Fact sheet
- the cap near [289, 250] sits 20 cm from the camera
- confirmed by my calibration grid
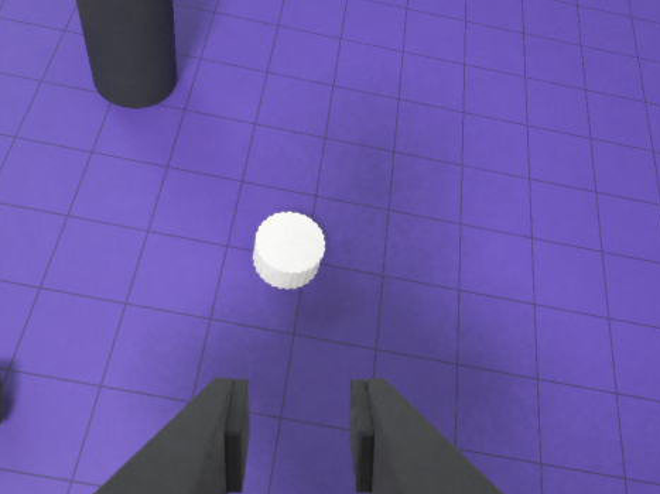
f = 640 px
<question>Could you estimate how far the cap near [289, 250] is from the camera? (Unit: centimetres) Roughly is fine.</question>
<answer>Using the given value, 20 cm.</answer>
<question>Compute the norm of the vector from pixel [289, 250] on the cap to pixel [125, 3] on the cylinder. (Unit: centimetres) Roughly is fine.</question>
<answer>Straight line: 9 cm.</answer>
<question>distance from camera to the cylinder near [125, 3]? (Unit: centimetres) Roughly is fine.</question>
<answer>The camera is 19 cm from the cylinder near [125, 3].</answer>
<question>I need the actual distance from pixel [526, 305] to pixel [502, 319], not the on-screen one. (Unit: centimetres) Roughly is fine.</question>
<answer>I get 1 cm.</answer>
